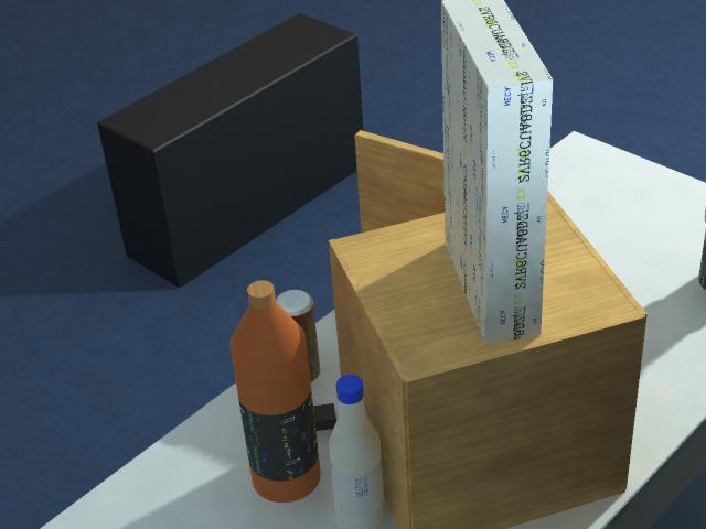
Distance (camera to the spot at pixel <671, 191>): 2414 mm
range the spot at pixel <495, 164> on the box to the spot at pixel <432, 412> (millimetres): 358
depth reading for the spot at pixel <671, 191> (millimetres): 2414
